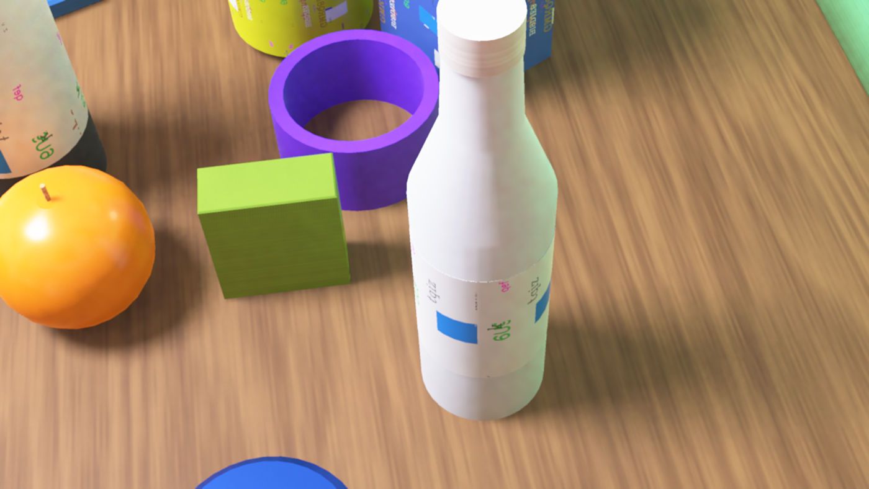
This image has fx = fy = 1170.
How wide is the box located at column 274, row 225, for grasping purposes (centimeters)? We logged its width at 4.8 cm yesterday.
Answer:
4.8
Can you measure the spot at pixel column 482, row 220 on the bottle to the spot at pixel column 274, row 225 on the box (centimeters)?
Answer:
11.1
